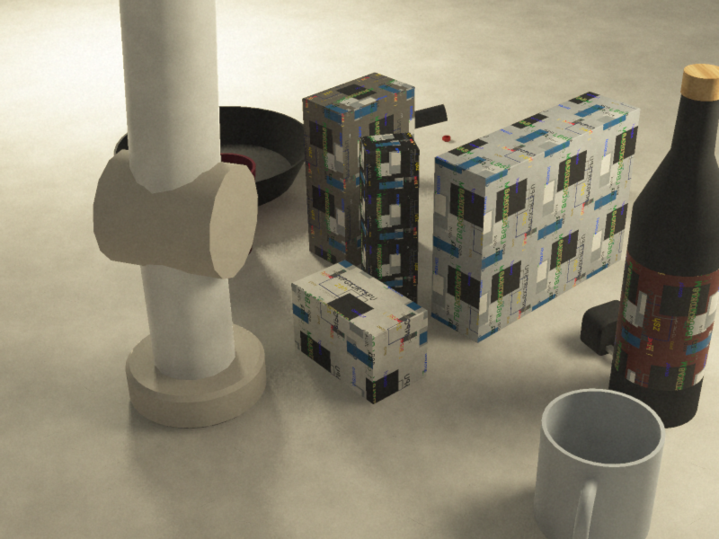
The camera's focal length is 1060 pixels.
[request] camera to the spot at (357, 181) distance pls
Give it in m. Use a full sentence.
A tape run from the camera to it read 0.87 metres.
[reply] The camera is separated from the spot at (357, 181) by 0.87 metres.
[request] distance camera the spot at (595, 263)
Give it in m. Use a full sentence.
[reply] The z-distance from the camera to the spot at (595, 263) is 0.885 metres.
